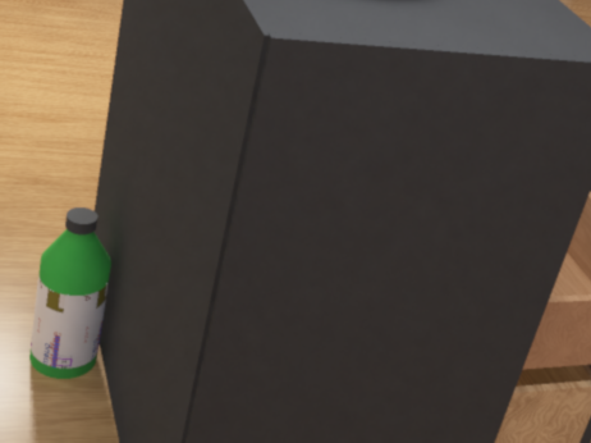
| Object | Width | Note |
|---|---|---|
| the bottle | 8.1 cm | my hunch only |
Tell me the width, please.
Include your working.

Distance: about 107.9 cm
Edges: (37, 288), (106, 298)
Apparent size = sqrt((106 - 37)^2 + (298 - 288)^2) = 70 px
Focal length: about 1060 px
True size = distance * apparent size / focal length = 107.9 * 70 / 1060 = 7.1 cm
